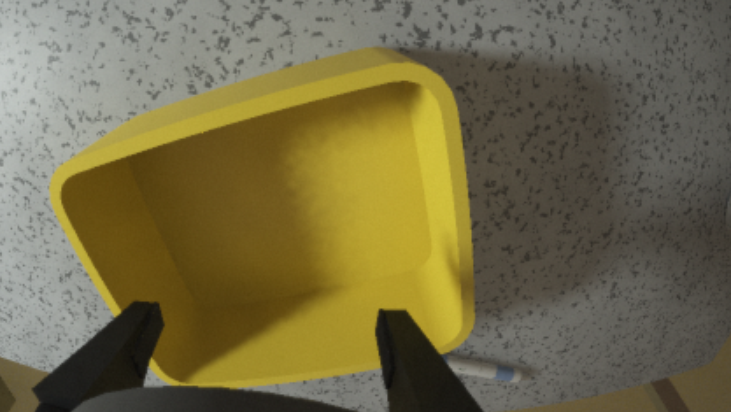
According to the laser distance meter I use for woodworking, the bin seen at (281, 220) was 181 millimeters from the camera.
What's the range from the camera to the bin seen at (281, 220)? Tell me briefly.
The bin seen at (281, 220) has a depth from the camera of 181 millimeters.

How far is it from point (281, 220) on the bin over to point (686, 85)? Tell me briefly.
A string stretched from point (281, 220) on the bin to point (686, 85) would measure 238 millimeters.

